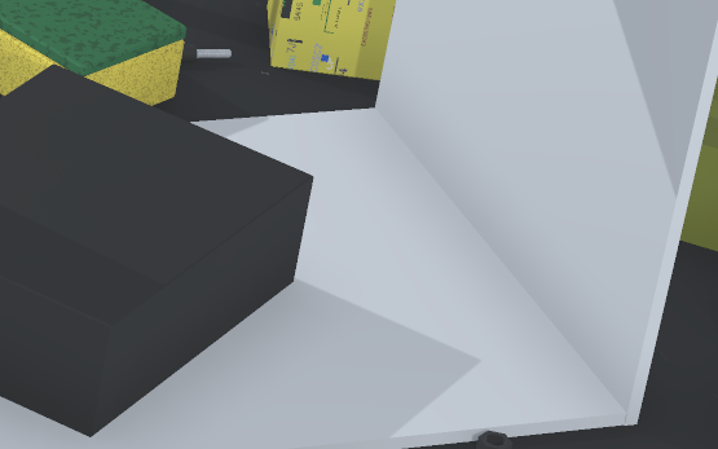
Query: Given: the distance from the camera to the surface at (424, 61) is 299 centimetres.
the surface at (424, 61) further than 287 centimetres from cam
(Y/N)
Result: Y.
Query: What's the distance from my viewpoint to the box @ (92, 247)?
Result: 275 centimetres.
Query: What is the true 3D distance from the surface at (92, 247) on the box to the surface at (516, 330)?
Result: I get 24 centimetres.
